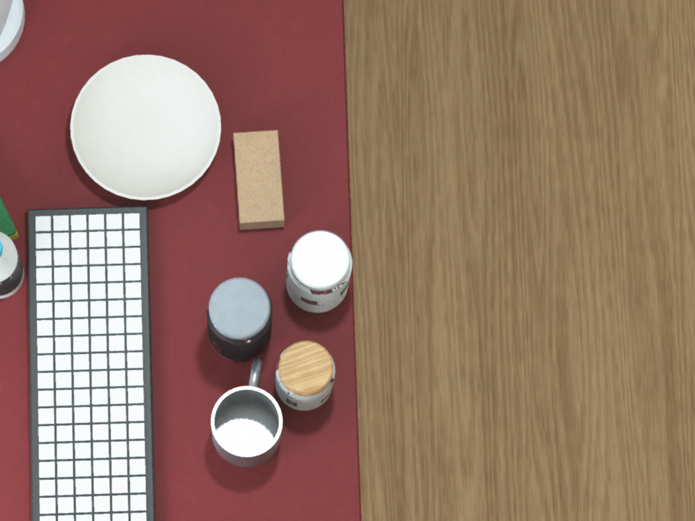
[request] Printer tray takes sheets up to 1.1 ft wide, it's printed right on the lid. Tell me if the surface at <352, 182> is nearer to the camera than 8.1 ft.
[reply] nope
